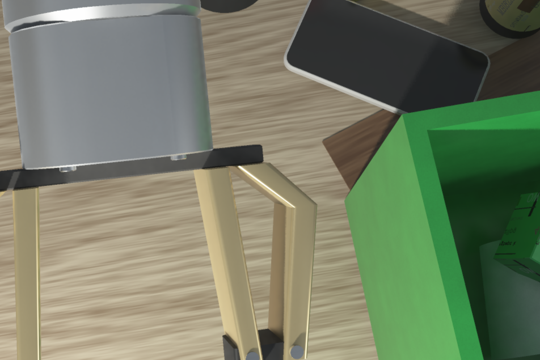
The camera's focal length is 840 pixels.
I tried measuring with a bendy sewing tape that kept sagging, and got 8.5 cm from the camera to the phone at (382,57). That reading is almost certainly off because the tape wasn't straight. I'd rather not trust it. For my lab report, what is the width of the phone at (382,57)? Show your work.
Depth ≈ 65.1 cm
Edges: (370, 103), (402, 20)
Size in pixels = √((402 − 370)² + (103 − 20)²) = 89 px
Actual size = depth × size in pixels ÷ focal length = 65.1 × 89 ÷ 840 = 6.9 cm
